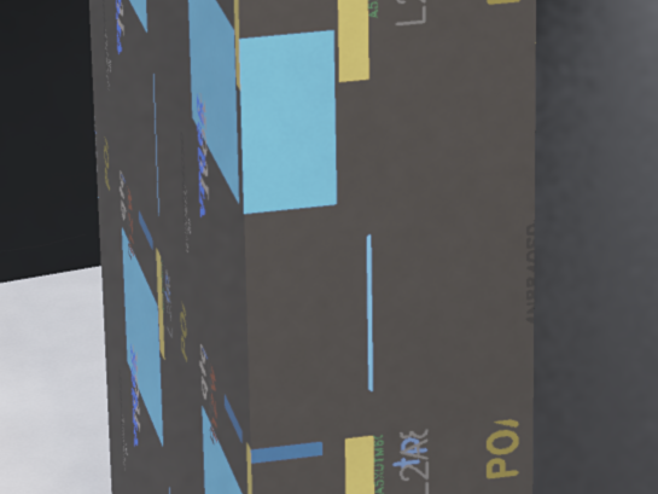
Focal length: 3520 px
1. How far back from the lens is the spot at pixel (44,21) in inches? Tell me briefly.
The depth is 51.8 inches.
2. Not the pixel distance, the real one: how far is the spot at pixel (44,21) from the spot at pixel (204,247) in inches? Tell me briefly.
24.1 inches
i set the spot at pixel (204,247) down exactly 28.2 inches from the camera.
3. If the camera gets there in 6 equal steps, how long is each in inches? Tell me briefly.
That comes to 4.7 inches.
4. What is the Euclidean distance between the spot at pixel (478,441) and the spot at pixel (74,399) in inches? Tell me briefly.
Straight line: 13.1 inches.
